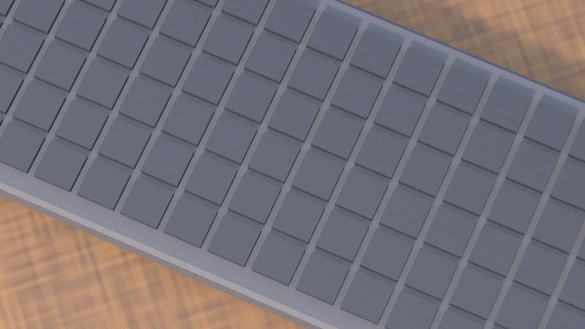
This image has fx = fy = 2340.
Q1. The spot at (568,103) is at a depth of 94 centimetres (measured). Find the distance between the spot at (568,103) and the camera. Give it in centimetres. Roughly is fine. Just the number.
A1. 94

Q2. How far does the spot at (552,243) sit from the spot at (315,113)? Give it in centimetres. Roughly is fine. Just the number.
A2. 11

